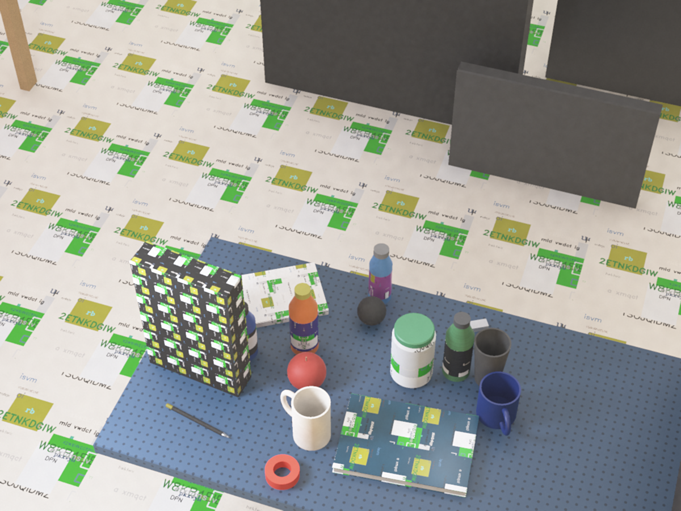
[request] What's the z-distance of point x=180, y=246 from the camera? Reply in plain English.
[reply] Point x=180, y=246 has a depth from the camera of 3.34 m.
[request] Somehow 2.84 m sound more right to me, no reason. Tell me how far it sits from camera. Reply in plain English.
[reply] Point x=180, y=246 has a depth from the camera of 3.34 m.
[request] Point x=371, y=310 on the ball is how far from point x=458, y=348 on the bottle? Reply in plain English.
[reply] The vector from point x=458, y=348 on the bottle to point x=371, y=310 on the ball has a length of 0.21 m.
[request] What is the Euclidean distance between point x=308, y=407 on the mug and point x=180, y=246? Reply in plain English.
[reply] A straight line from point x=308, y=407 on the mug to point x=180, y=246 would be 1.29 m long.
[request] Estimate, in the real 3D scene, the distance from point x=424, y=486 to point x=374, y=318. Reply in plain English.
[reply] Straight-line distance, point x=424, y=486 to point x=374, y=318: 0.36 m.
